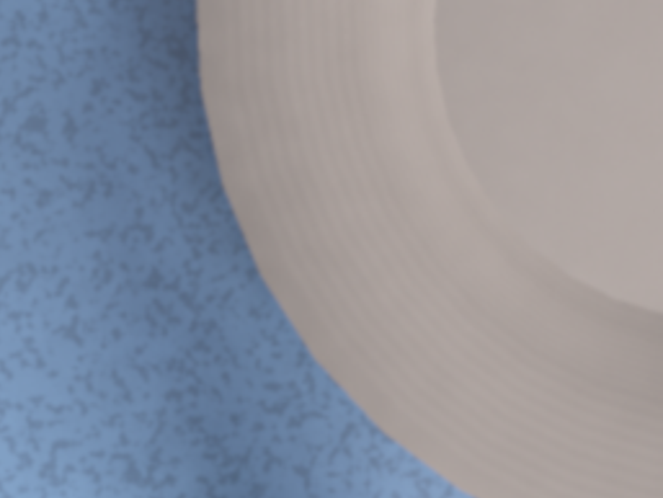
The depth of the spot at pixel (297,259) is 14.1 centimetres.
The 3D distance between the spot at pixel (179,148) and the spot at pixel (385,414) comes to 4.9 centimetres.
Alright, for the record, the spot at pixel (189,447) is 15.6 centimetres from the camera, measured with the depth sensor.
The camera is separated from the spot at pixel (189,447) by 15.6 centimetres.
